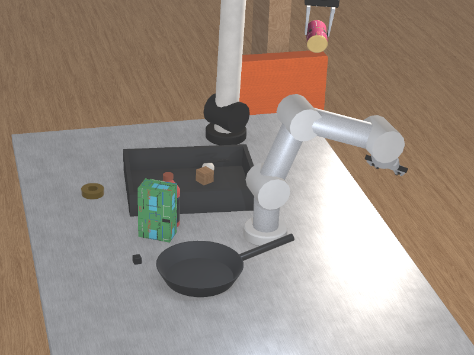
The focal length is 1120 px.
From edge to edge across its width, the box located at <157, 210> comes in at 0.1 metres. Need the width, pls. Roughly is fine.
0.1 metres

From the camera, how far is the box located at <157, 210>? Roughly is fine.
2.9 metres

